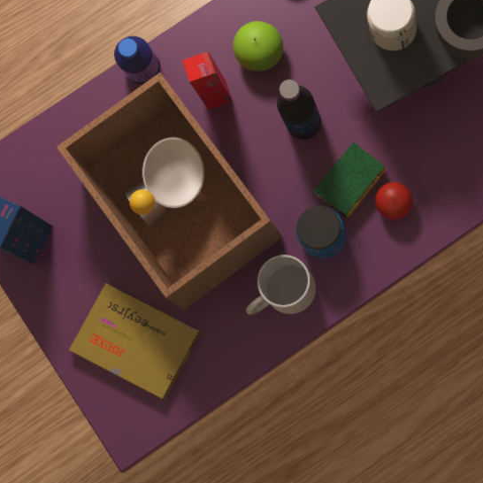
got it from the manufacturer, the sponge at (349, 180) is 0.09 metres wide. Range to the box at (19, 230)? The depth is 3.07 metres.
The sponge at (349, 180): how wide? You said it's 0.09 metres.
